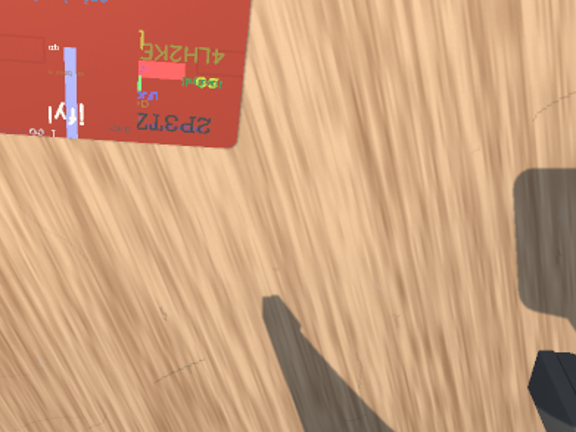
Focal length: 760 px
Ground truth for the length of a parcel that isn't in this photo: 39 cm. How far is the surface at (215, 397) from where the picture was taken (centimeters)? 29.4
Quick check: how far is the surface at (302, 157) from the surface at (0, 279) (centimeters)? 11.2
